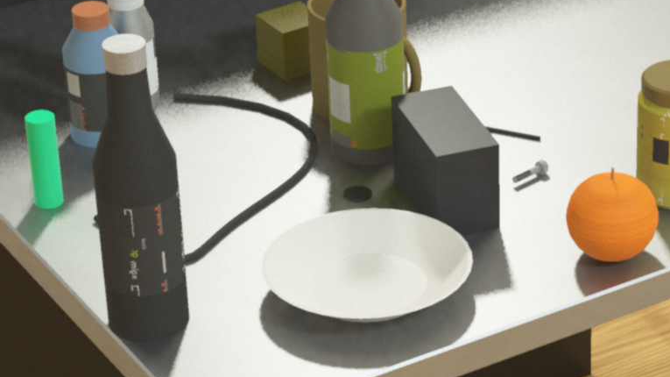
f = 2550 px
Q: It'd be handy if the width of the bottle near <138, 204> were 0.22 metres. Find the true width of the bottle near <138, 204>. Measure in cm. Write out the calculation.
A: Distance from the camera ~ 183.7 cm
Opposite edges: (94, 191), (178, 184)
Span in the image = sqrt((178 - 94)**2 + (191 - 184)**2) = 84 px
Physical span = distance from the camera * span in the image / focal length = 183.7 * 84 / 2550 = 6.1 cm
